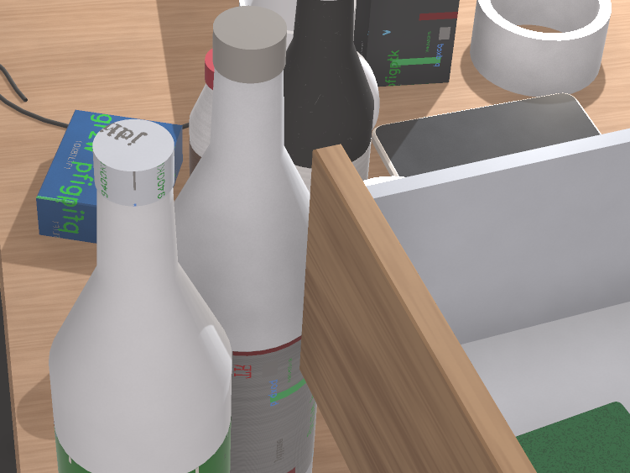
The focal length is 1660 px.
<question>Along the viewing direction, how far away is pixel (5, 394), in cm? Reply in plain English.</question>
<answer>Depth: 194.6 cm.</answer>
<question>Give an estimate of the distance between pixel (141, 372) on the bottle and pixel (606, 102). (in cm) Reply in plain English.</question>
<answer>It's about 56.7 cm.</answer>
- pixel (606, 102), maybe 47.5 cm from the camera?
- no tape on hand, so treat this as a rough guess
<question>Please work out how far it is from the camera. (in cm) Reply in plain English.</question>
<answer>Its depth is about 113.5 cm.</answer>
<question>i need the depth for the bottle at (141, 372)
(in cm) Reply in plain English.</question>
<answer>About 65.7 cm from the camera.</answer>
